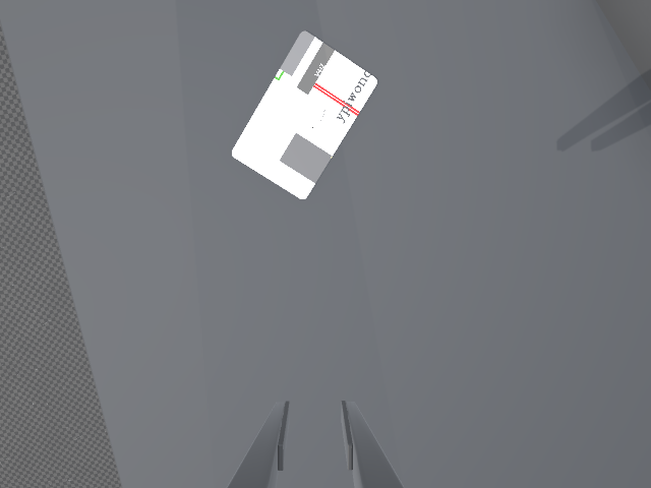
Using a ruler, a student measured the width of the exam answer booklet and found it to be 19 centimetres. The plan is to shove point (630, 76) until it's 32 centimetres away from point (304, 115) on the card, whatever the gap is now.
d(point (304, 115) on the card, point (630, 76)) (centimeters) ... 20
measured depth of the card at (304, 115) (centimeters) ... 26
